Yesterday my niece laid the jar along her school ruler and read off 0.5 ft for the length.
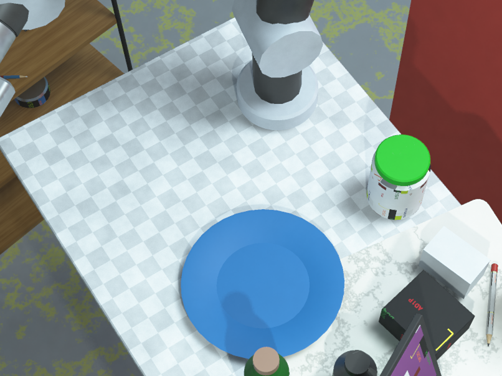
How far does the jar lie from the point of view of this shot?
5 ft

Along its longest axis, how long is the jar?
0.5 ft

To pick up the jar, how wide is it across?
0.3 ft

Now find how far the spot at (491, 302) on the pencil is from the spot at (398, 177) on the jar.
0.9 ft

